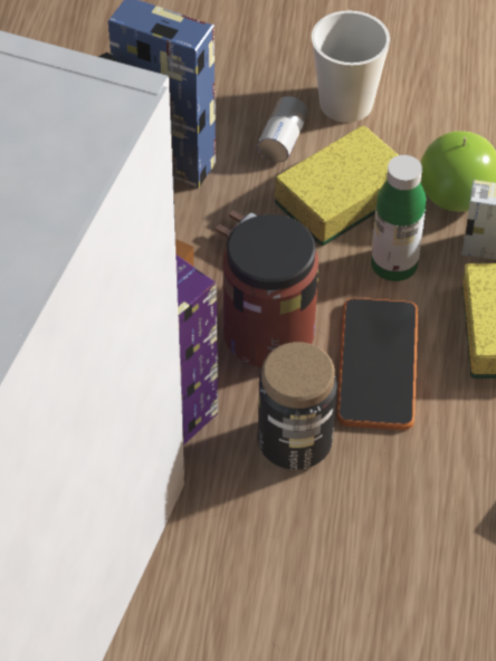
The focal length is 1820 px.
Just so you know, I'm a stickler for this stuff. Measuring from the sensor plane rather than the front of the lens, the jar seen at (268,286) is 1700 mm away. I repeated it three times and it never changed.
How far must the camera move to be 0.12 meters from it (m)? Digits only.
1.58

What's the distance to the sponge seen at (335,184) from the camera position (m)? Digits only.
1.9

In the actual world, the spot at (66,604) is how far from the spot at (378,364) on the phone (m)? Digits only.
0.49

